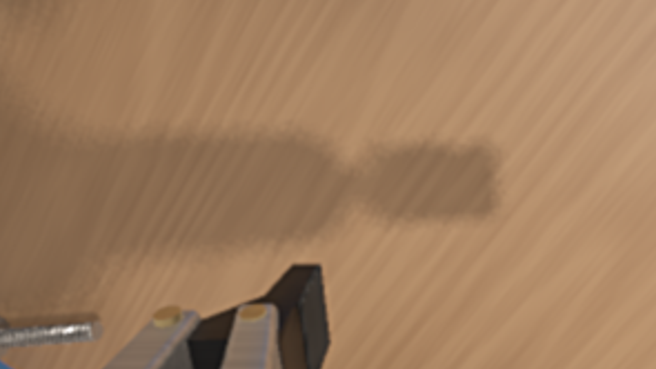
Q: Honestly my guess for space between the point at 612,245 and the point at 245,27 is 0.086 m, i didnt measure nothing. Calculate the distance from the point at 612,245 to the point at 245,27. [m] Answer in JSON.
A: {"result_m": 0.159}
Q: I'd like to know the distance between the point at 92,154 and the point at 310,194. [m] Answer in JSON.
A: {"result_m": 0.083}
